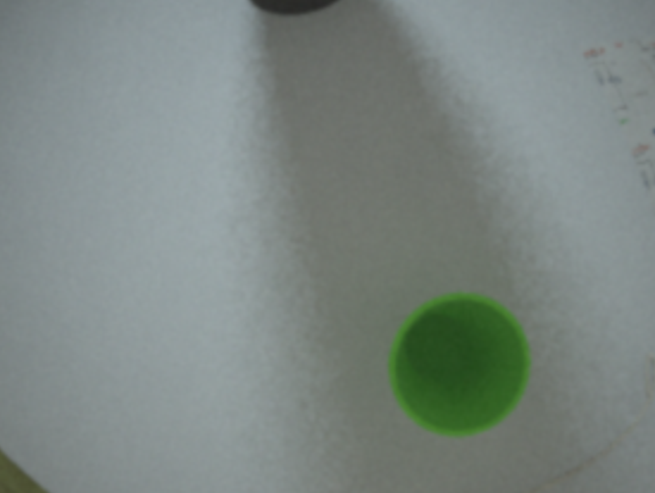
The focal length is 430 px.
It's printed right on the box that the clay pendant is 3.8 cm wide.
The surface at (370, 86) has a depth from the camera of 29.4 cm.
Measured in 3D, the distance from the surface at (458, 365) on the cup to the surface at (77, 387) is 29 cm.
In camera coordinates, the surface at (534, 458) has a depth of 25.1 cm.
